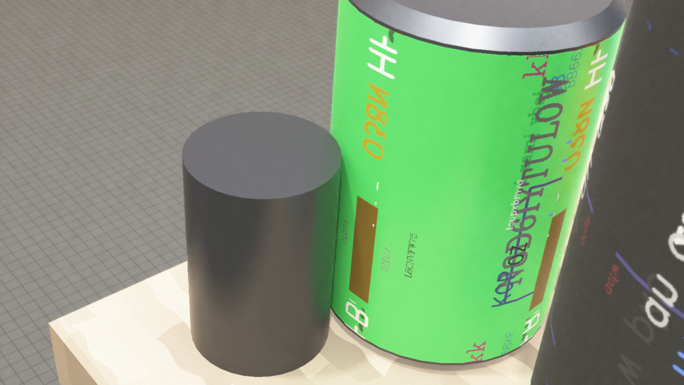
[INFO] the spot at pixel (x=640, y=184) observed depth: 13.9 cm
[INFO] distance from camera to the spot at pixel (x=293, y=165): 23.4 cm
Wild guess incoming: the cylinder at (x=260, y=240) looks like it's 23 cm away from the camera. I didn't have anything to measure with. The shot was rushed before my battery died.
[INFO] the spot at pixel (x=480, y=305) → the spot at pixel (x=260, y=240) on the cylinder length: 6.6 cm
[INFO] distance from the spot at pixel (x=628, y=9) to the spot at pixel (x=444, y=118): 257.2 cm
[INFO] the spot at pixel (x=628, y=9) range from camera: 259.9 cm
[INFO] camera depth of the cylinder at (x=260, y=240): 22.9 cm
